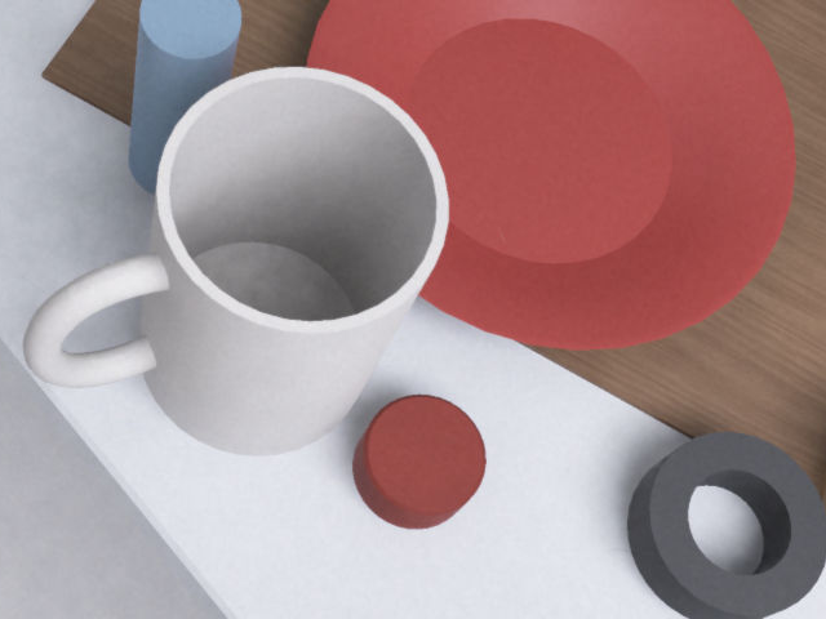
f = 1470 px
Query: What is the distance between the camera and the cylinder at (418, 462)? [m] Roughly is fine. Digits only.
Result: 0.43
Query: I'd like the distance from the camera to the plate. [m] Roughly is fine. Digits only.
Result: 0.49
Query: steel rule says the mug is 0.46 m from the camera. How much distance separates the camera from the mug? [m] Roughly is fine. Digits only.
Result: 0.46
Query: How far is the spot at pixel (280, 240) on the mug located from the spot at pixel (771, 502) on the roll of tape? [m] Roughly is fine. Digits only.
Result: 0.17
